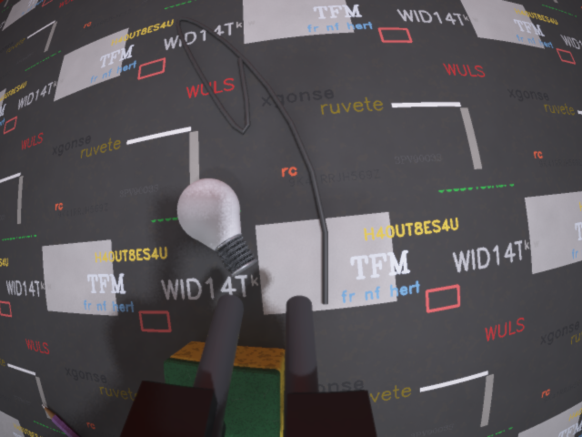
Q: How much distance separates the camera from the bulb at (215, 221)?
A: roughly 14.9 centimeters
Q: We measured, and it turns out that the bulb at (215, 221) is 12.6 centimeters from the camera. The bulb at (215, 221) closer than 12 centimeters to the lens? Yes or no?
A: no
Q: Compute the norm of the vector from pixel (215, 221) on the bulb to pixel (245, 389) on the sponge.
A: roughly 7.2 centimeters
